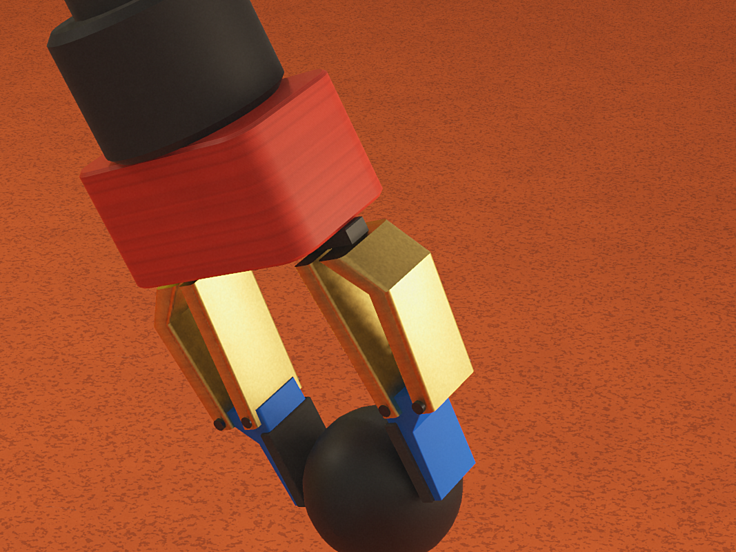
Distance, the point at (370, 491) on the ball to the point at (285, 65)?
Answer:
About 199.6 centimeters, straight-line.
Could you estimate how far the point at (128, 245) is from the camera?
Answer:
That's 59.4 centimeters.
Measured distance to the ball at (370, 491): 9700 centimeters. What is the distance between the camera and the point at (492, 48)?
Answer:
Its depth is about 269.9 centimeters.
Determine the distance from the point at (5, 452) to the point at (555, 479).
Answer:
~39.9 centimeters
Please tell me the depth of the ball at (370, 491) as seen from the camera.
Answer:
It looks closer to 59.6 centimeters, so I'd double-check that 9700 centimeters.
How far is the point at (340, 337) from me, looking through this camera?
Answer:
It's 57.4 centimeters away.
